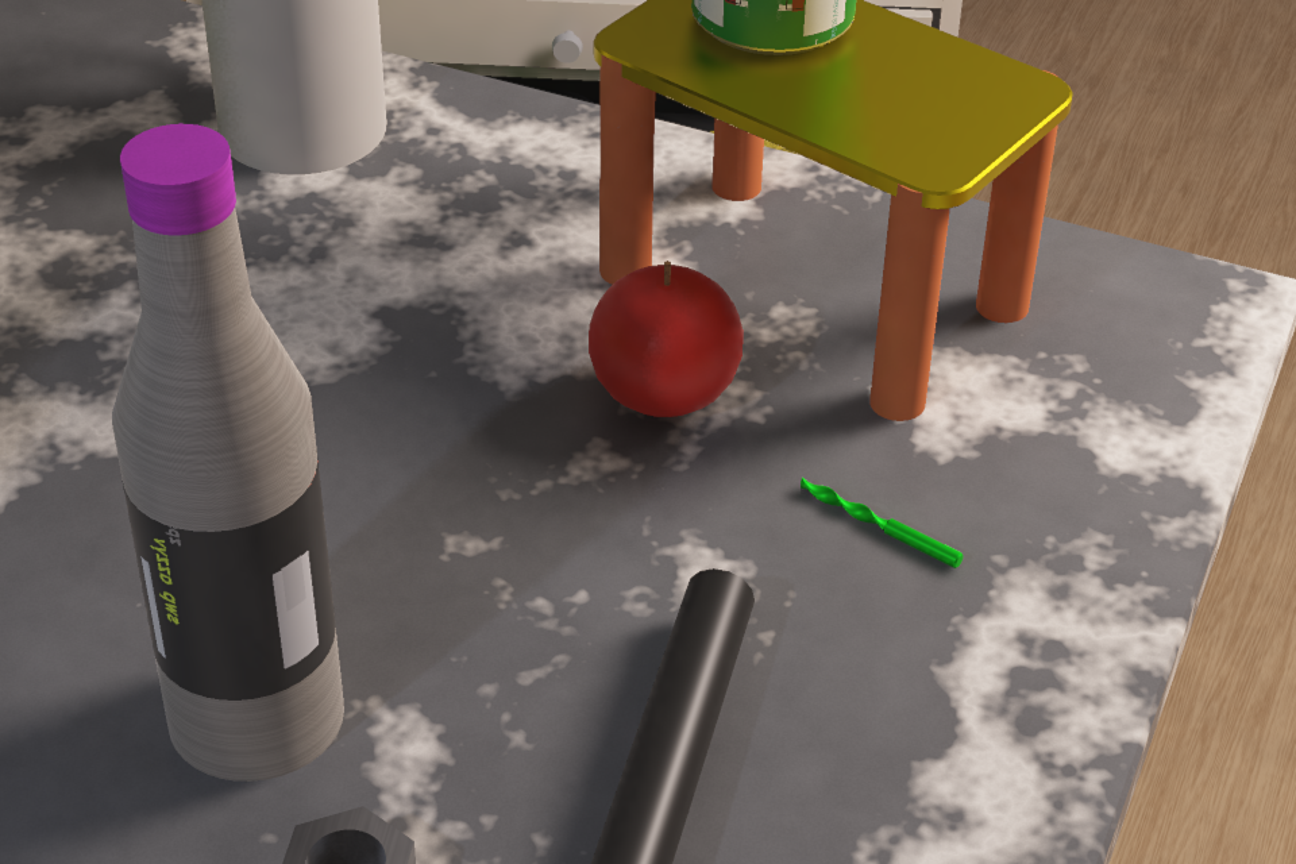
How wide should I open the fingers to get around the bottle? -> Around 59 millimetres across.
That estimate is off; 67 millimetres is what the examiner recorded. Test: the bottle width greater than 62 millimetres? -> Yes
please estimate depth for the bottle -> Depth: 772 millimetres.
